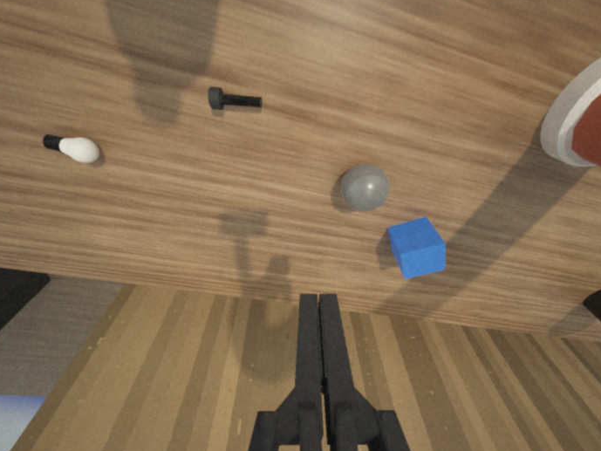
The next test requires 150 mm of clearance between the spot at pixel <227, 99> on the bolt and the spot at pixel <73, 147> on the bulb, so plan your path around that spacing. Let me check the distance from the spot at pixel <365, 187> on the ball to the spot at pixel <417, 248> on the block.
94 mm
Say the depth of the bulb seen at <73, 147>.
188 mm
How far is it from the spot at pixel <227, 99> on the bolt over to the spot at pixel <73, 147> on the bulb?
131 mm
